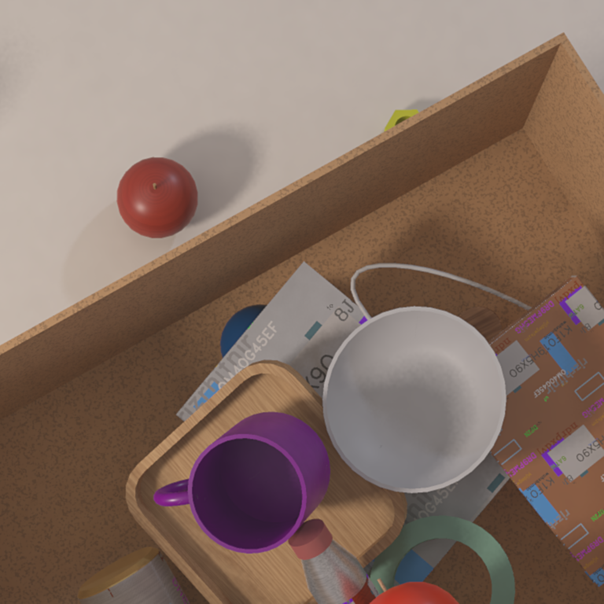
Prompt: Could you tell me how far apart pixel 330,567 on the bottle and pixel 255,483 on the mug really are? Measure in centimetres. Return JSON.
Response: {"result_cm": 9}

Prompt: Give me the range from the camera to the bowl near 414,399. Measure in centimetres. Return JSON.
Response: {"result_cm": 146}

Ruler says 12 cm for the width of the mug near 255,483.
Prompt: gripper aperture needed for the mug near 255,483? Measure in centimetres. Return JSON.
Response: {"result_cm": 12}

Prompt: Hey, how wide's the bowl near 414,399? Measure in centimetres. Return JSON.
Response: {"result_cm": 14}

